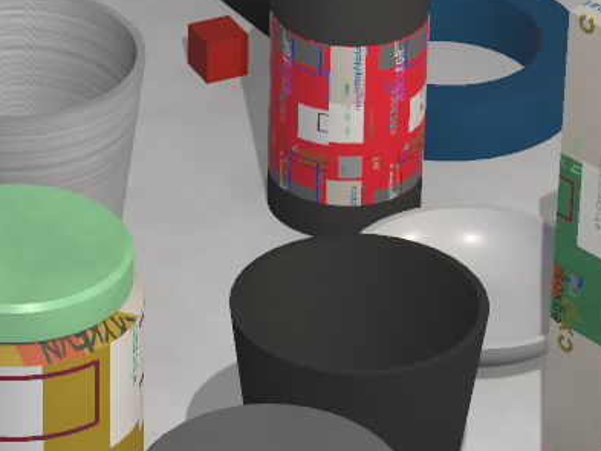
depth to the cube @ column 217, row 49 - 5.4 ft.
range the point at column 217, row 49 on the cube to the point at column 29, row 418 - 1.1 ft.
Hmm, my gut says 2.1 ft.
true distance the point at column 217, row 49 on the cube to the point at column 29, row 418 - 1.1 ft.
